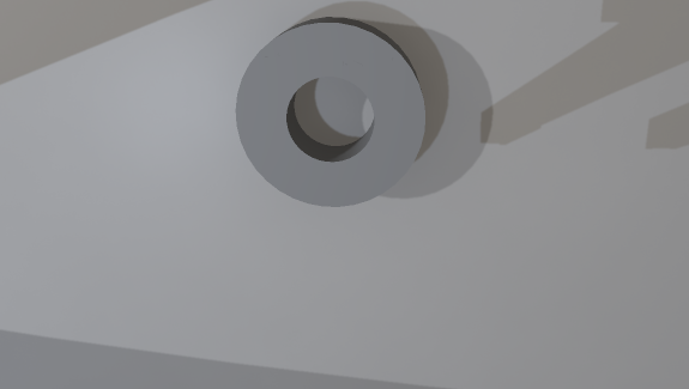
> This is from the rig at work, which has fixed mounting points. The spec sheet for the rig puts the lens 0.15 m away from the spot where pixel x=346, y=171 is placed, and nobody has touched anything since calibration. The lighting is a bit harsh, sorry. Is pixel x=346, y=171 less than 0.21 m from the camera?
yes
